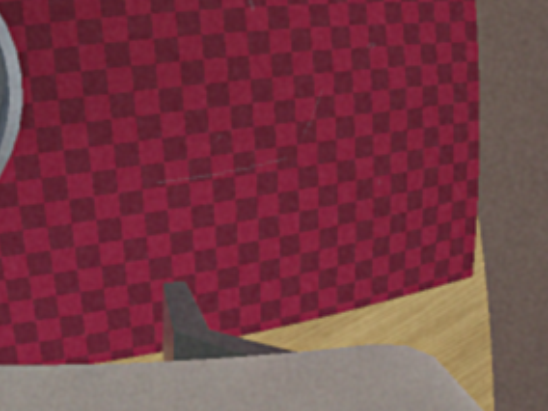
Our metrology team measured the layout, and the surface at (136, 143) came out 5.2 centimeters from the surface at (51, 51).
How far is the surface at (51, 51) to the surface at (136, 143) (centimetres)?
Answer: 5.2
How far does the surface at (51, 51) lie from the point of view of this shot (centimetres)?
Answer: 23.1
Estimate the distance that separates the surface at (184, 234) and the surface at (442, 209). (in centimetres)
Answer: 14.4
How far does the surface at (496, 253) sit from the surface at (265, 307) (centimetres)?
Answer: 124.1
